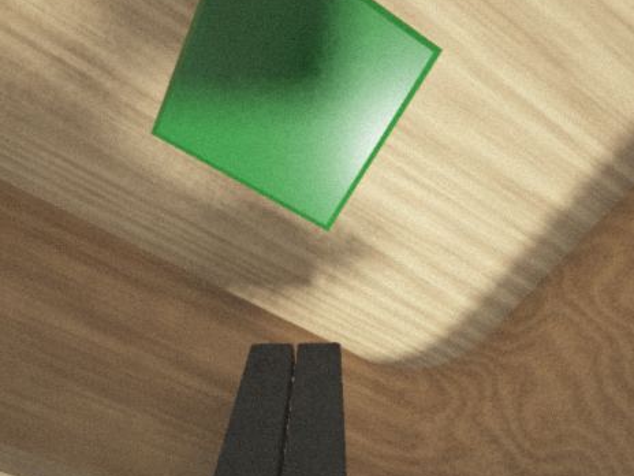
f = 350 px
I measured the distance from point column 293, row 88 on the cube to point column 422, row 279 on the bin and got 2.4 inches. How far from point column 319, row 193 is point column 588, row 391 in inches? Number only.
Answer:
2.5
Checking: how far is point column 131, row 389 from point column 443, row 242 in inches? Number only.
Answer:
2.8
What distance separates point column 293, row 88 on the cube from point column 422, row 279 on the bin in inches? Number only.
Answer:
2.4
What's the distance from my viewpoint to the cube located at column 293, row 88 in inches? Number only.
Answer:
1.8
